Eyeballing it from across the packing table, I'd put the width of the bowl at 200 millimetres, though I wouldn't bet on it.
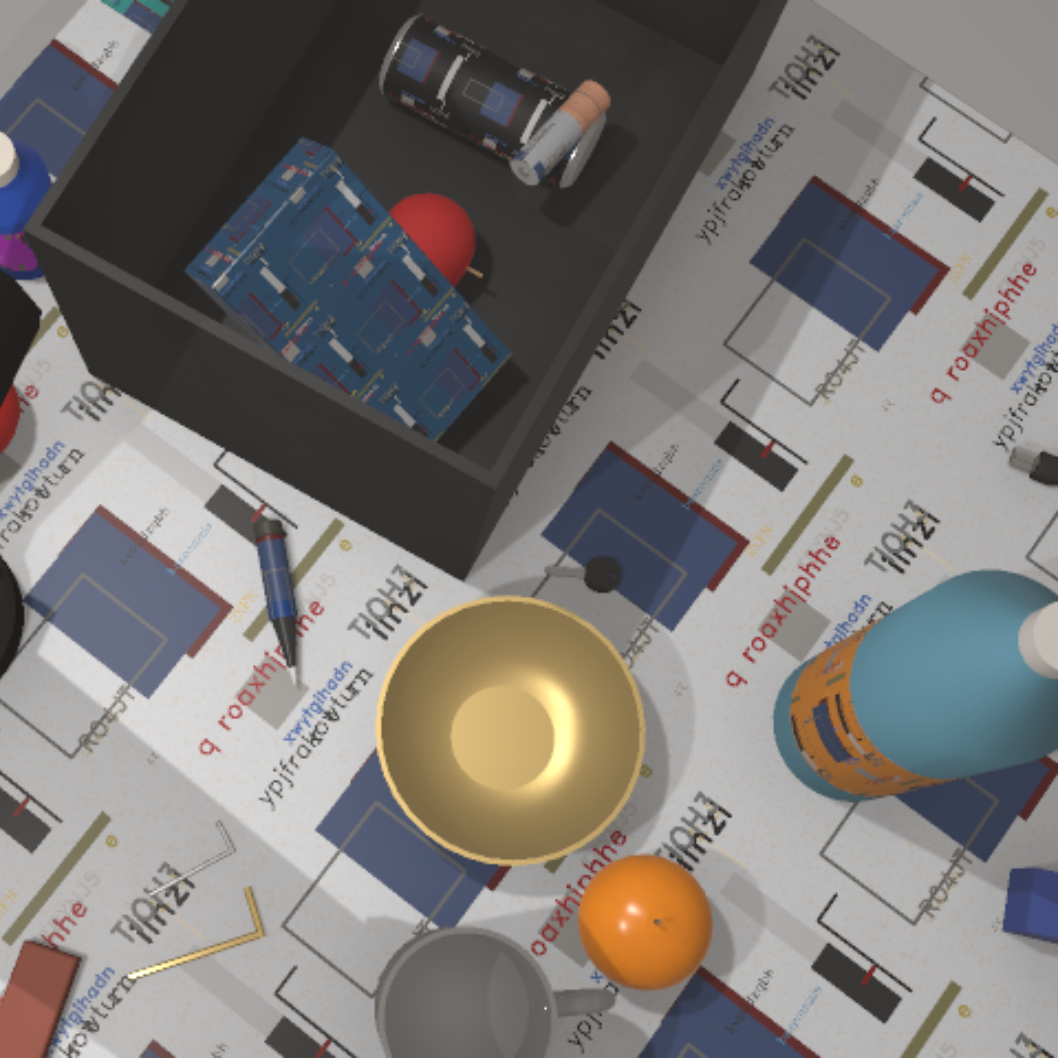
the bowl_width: 148 millimetres
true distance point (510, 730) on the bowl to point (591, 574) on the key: 105 millimetres
